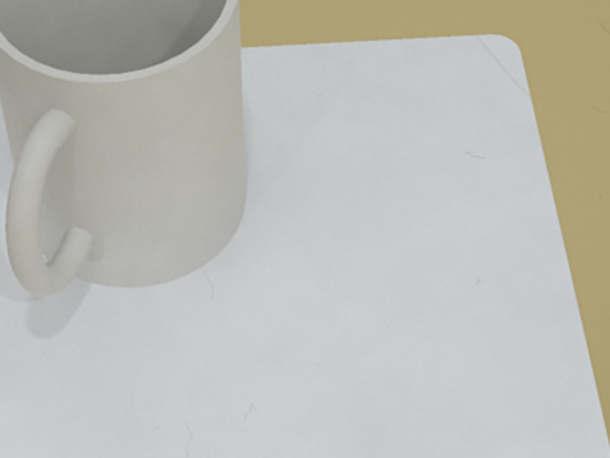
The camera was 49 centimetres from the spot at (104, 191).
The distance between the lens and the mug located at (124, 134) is 46.9 centimetres.
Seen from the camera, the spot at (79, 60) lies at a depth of 54.5 centimetres.
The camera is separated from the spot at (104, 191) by 49 centimetres.
